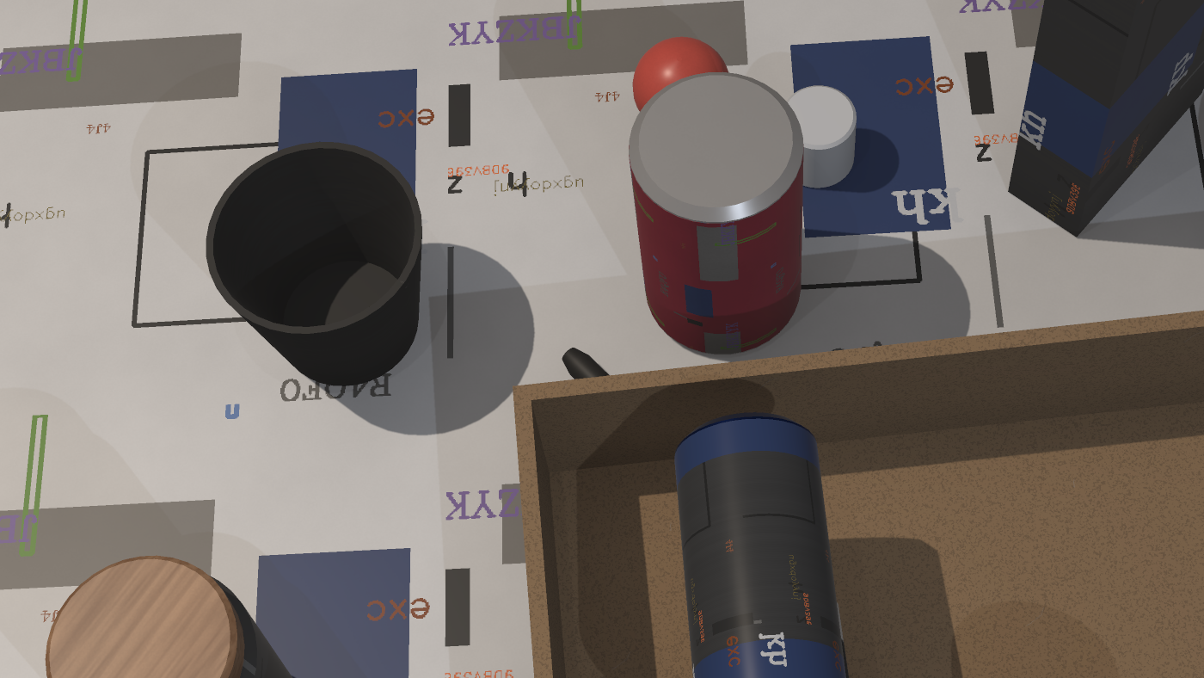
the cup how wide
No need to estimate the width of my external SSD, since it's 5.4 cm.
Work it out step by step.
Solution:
Distance ≈ 88.3 cm
Edges: (244, 171), (415, 334)
Size in the image = √((415 - 244)² + (334 - 171)²) = 236 px
Focal length ≈ 2150 px
Physical size = distance × size in the image / focal length = 88.3 × 236 / 2150 = 9.7 cm
